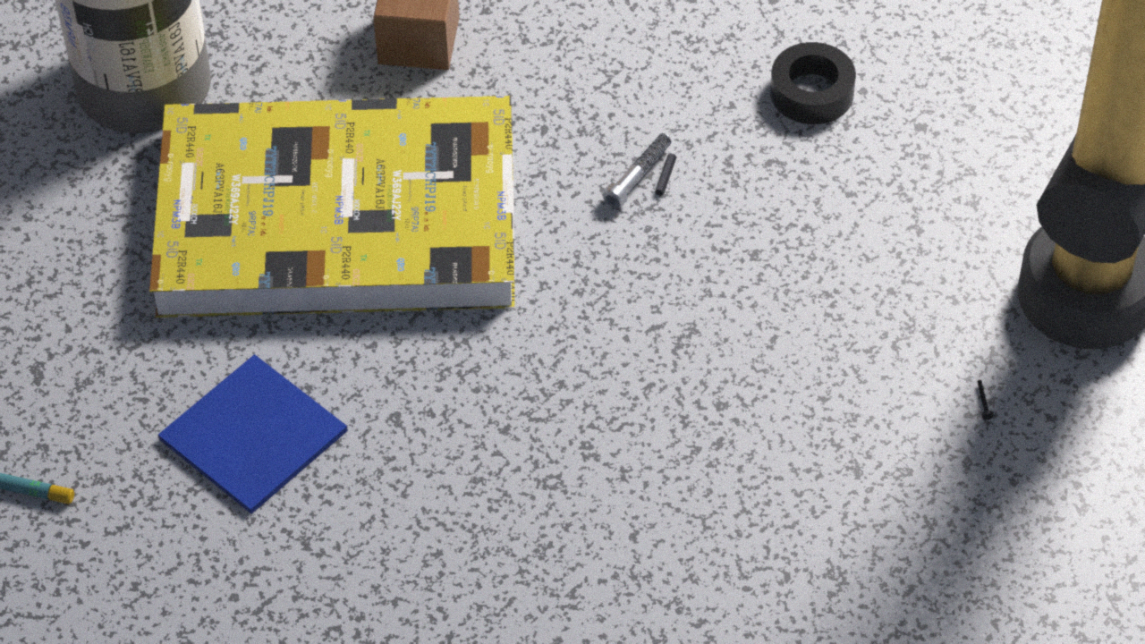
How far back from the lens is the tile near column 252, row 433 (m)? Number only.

1.69

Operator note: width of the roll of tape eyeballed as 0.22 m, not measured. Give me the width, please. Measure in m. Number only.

0.05

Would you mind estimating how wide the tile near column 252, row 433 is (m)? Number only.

0.08

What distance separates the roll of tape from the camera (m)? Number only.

1.82

